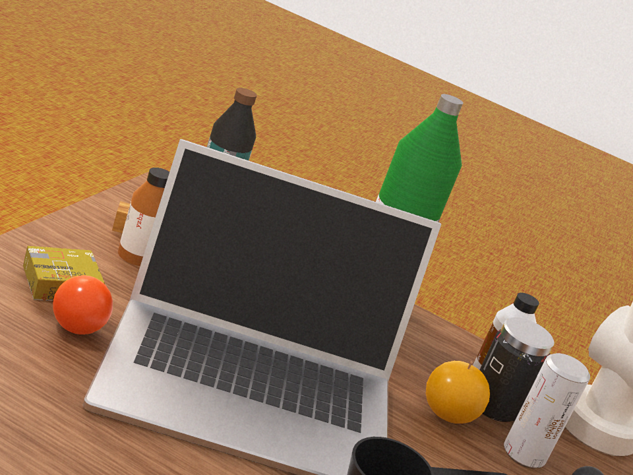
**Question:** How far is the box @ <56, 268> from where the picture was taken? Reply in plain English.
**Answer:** Depth: 124.6 centimeters.

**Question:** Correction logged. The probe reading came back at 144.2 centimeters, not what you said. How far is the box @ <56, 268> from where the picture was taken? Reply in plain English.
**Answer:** It's 144.2 centimeters away.

